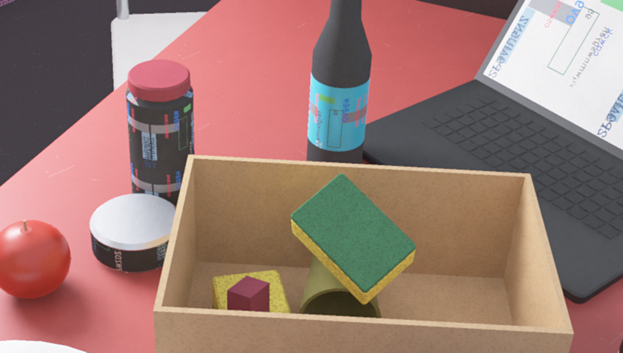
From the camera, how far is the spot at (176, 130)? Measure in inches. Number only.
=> 36.9
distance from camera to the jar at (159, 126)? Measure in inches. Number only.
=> 36.5
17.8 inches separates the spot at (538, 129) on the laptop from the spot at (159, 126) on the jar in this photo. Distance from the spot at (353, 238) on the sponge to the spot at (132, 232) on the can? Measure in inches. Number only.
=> 9.1
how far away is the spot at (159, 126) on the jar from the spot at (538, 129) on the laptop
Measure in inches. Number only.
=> 17.8
